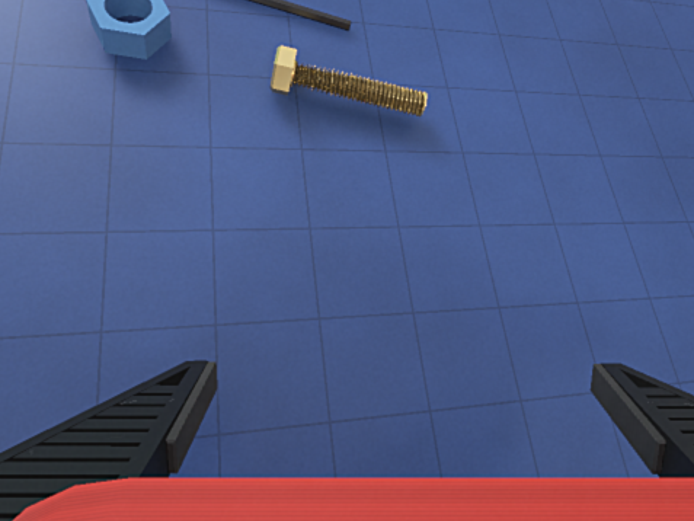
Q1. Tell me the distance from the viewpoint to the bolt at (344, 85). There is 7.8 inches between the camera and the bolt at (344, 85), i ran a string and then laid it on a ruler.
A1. 7.8 inches

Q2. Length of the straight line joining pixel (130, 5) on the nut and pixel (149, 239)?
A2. 3.3 inches

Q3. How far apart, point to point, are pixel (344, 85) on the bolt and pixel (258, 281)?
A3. 2.9 inches

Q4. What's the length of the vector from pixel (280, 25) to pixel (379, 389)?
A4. 5.2 inches

